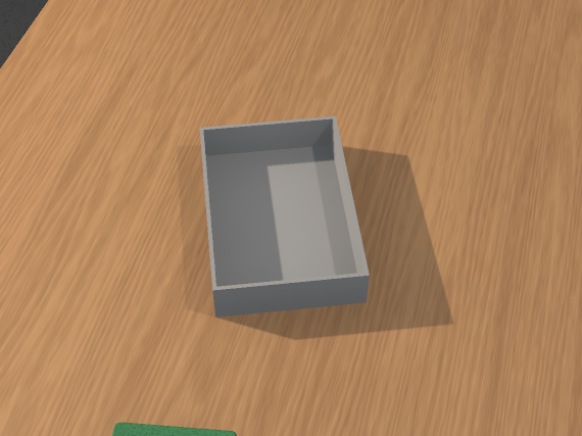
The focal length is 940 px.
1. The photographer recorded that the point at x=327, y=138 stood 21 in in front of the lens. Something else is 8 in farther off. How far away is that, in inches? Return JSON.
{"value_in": 29}
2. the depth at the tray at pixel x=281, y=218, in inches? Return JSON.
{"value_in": 19.8}
